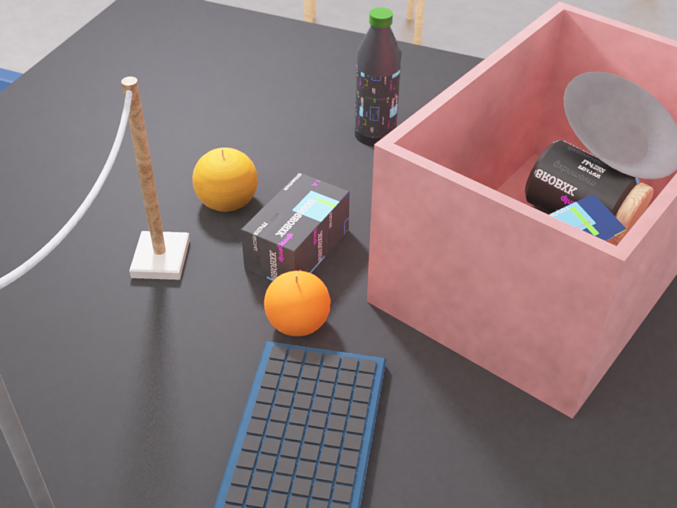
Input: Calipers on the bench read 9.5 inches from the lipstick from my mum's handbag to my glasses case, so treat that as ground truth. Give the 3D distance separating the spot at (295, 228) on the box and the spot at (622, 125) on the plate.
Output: 15 inches.
